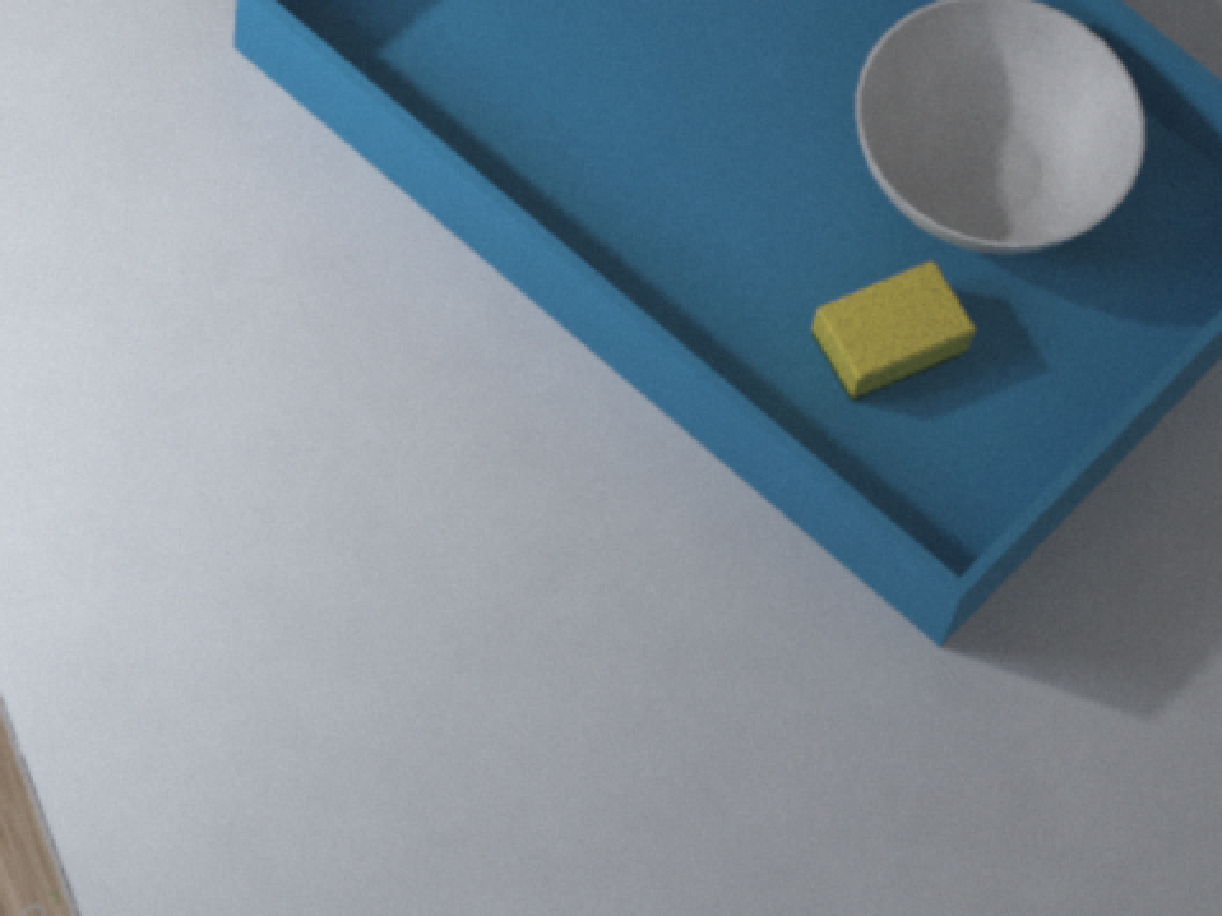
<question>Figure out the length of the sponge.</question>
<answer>0.09m</answer>
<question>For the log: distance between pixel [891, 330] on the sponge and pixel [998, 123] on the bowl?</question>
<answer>0.19m</answer>
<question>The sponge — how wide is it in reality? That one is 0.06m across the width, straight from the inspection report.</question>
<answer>0.06m</answer>
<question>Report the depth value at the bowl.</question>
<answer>2.88m</answer>
